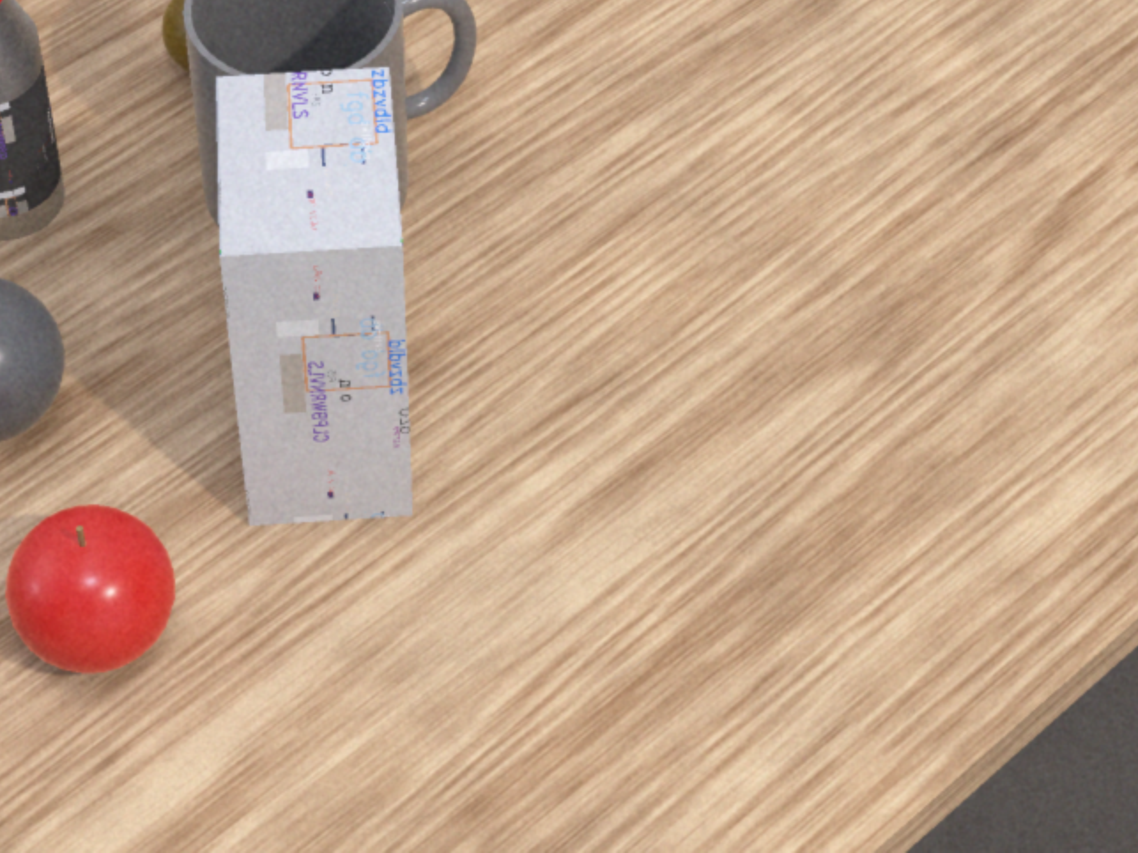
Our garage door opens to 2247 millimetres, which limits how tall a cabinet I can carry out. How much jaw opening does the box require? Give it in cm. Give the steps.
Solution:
Depth ≈ 102.9 cm
Edges: (226, 301), (404, 291)
Size in the image = √((404 - 226)² + (301 - 291)²) = 178 px
Focal length ≈ 2900 px
True size = depth × size in the image / focal length = 102.9 × 178 / 2900 = 6.3 cm
